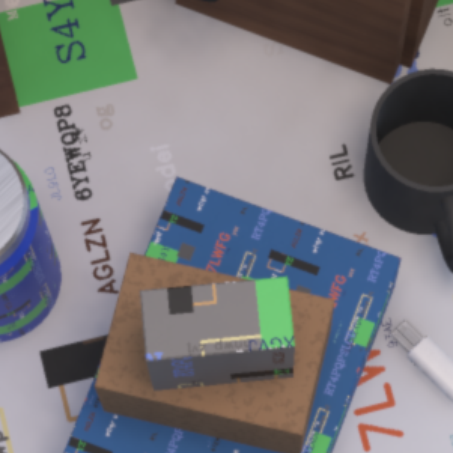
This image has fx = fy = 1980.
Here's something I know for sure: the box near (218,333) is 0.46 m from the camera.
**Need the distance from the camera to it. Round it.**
Using the given value, 0.46 m.

